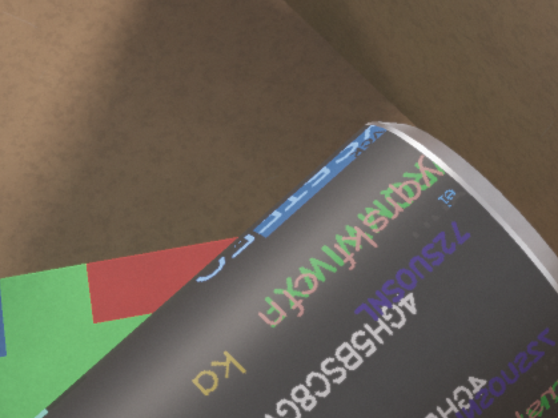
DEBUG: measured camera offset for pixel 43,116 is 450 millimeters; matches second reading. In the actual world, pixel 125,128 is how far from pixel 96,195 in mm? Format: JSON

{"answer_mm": 17}

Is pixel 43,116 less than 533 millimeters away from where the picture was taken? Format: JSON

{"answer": true}

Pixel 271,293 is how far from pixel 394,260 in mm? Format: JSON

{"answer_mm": 18}

